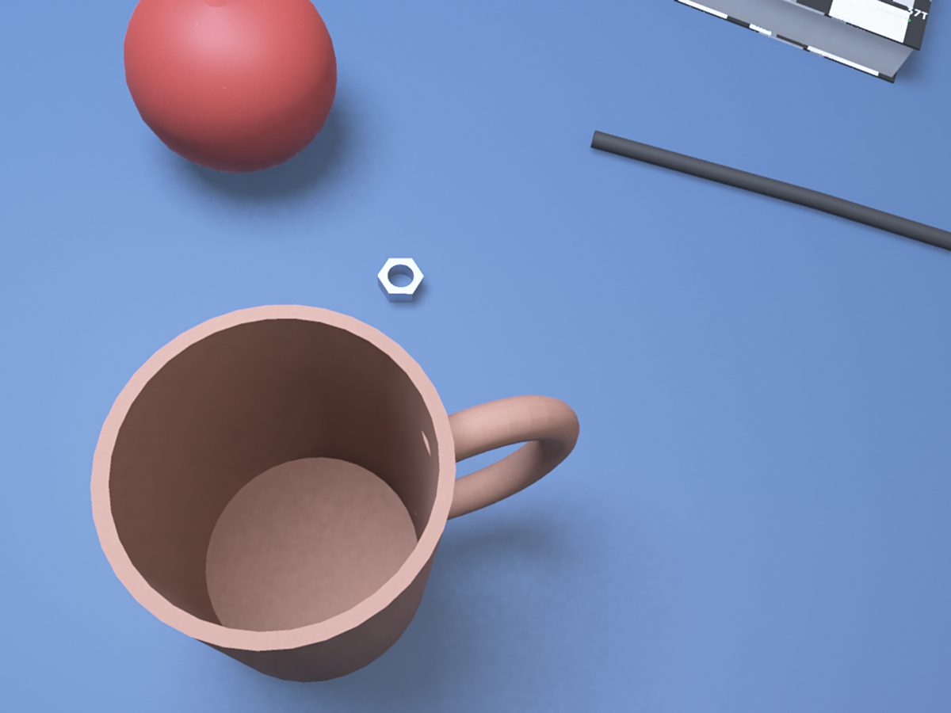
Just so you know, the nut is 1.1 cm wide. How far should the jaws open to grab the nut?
I'll go with the given 1.1 cm.
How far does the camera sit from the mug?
That's 19 cm.
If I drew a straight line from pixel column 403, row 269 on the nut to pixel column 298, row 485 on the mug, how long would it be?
Straight line: 6.1 cm.
